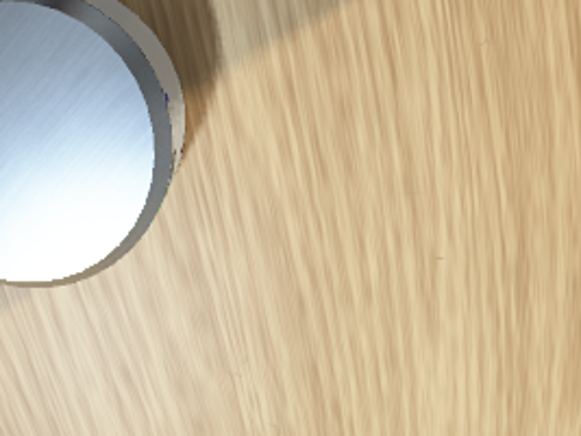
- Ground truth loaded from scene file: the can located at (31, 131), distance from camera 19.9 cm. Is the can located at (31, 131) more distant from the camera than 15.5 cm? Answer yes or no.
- Yes.
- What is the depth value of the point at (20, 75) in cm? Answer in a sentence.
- Along the camera's viewing axis, the point at (20, 75) is 19.3 cm out.
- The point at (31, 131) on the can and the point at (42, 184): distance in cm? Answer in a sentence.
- Measured in 3D, the distance from the point at (31, 131) on the can to the point at (42, 184) is 1.6 cm.
